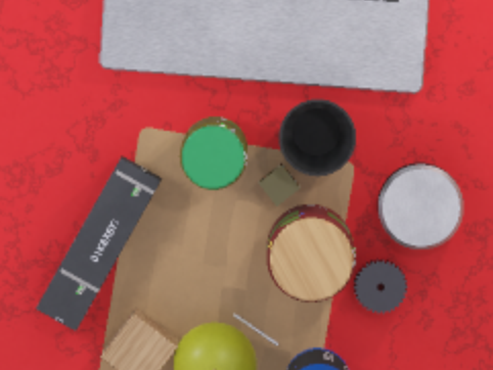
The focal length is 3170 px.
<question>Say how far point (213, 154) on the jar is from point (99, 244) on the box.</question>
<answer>That's roughly 0.17 metres.</answer>
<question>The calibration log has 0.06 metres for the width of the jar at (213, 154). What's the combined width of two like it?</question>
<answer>It works out to 0.12 metres.</answer>
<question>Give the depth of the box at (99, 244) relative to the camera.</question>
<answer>2.98 metres from the camera.</answer>
